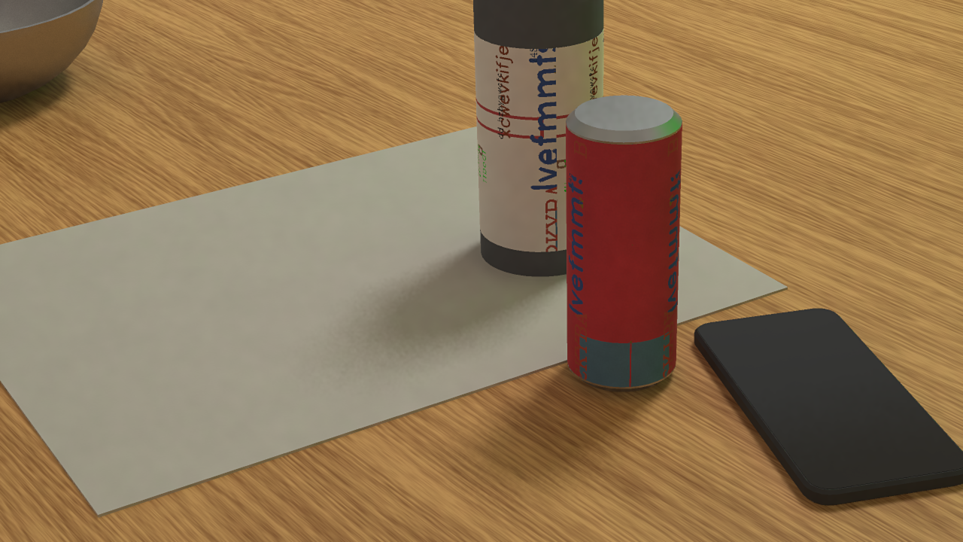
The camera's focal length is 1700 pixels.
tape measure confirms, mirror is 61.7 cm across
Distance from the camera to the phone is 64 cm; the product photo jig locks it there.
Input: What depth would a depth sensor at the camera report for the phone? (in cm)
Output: The camera is 64 cm from the phone.
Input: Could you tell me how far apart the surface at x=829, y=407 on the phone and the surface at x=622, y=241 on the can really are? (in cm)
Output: 10 cm
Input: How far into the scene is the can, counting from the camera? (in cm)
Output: It's 63.3 cm away.
